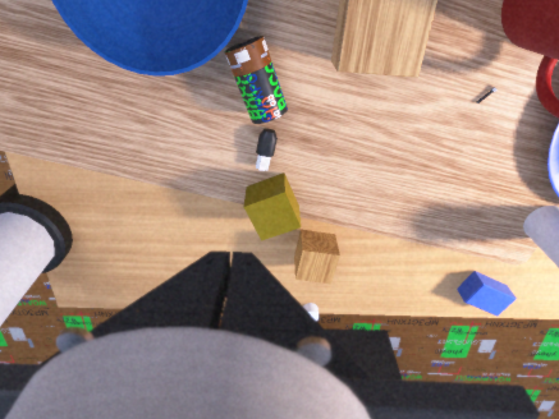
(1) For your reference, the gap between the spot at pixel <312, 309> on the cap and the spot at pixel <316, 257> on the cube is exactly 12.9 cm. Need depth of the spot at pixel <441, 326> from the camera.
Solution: About 205.7 cm
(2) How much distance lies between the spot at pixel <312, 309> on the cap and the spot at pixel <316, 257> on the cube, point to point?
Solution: 12.9 cm
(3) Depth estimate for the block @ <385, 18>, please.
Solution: About 36.6 cm
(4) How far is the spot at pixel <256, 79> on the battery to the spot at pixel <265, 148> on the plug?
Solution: About 8.7 cm
